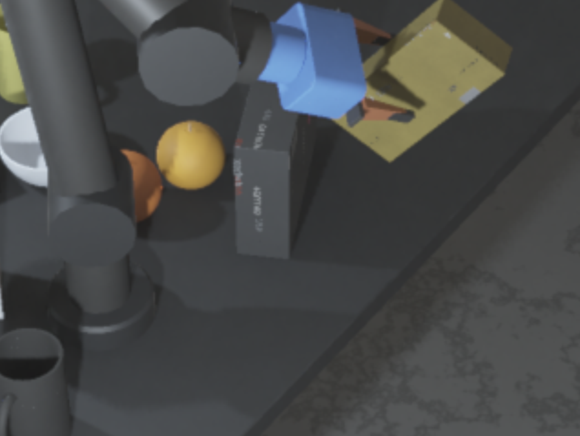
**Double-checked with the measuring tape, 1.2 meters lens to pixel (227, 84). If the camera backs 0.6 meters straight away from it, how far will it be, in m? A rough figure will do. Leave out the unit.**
1.8

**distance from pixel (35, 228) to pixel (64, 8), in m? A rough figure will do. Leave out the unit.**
0.3

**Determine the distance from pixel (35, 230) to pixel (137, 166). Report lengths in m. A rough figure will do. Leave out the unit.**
0.1

